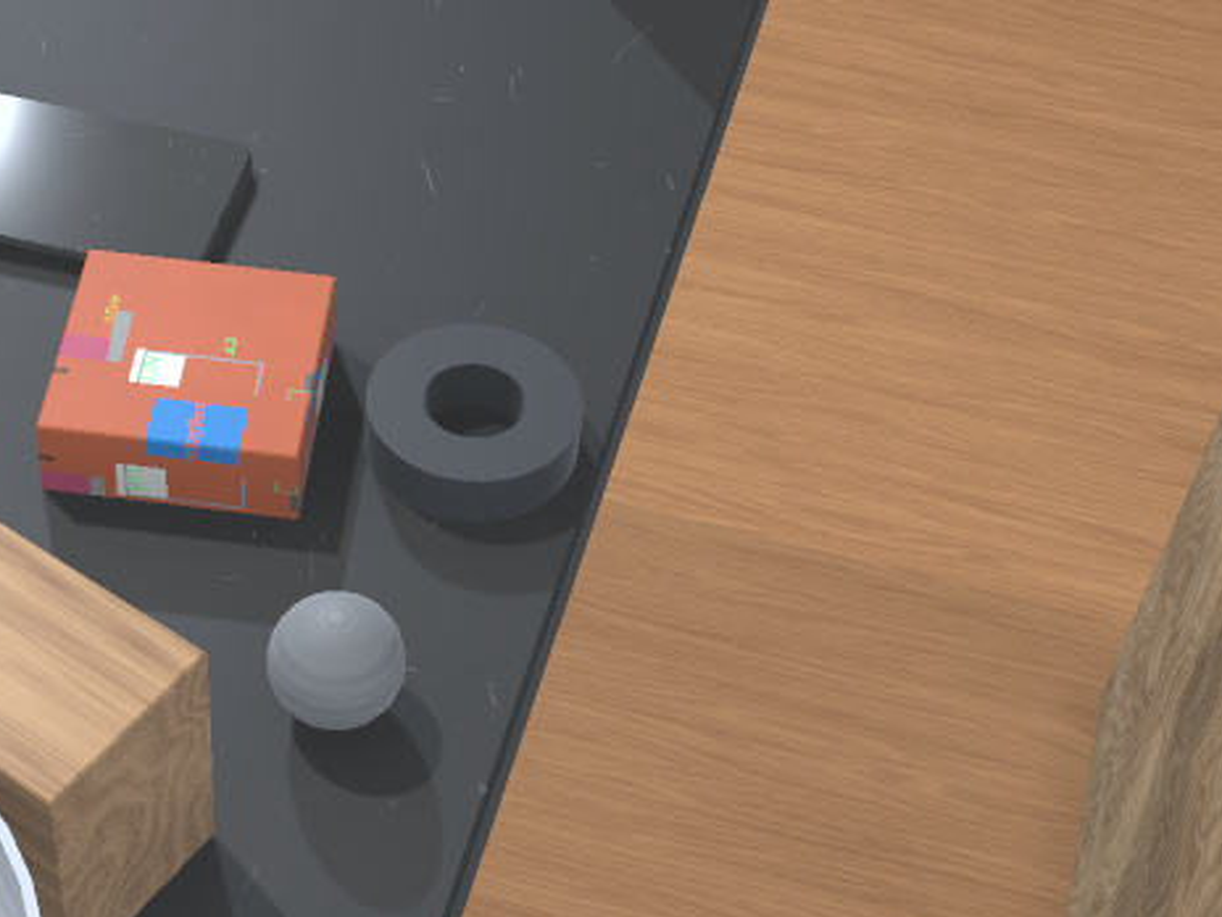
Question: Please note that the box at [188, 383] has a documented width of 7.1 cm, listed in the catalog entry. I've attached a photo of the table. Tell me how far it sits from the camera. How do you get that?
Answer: Actual size ≈ 7.1 cm (as stated)
Edge pixels: (53, 366), (320, 398)
Size in the image = sqrt((320 - 53)^2 + (398 - 366)^2) = 269 px
Focal length ≈ 2490 px
Distance = focal length * actual size / size in the image = 2490 * 7.1 / 269 = 65.7 cm
